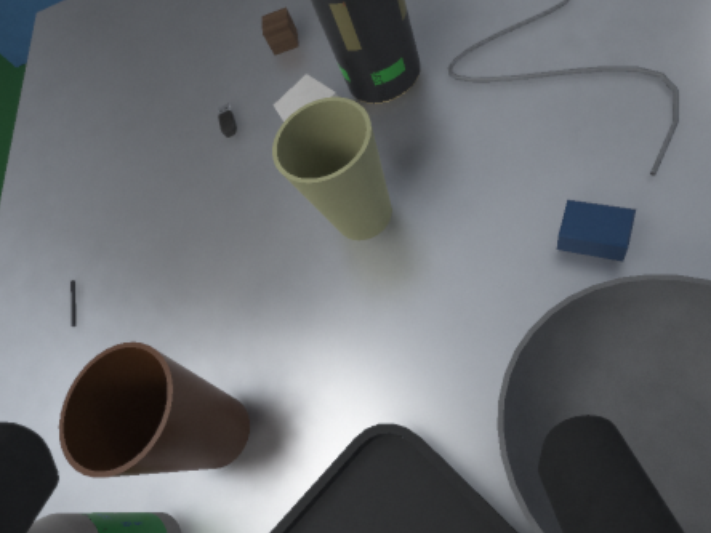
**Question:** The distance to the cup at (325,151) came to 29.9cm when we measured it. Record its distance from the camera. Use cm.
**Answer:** 29.9cm

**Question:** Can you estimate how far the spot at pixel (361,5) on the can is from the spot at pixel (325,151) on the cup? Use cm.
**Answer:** ~8.5cm

